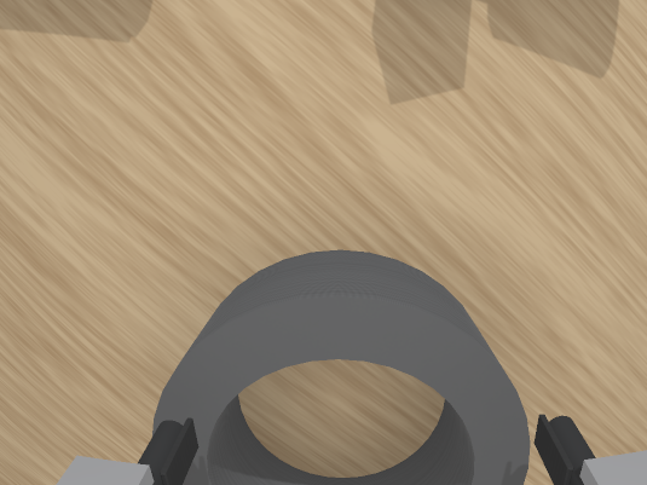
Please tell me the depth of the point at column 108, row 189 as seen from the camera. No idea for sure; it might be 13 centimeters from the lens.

16.8 centimeters.

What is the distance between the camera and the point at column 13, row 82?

16.2 centimeters from the camera.

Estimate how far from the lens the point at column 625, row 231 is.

Close to 16.3 centimeters.

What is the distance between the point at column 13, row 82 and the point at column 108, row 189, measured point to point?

roughly 5.7 centimeters

